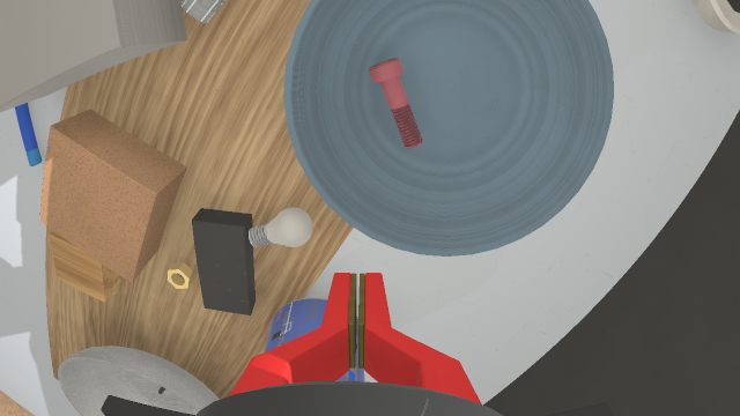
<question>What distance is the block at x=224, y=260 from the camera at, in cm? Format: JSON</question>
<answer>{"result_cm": 20.5}</answer>
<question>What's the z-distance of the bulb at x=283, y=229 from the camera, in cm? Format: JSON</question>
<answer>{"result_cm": 19.2}</answer>
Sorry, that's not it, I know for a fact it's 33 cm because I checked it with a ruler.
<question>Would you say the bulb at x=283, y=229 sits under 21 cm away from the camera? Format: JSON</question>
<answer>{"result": false}</answer>
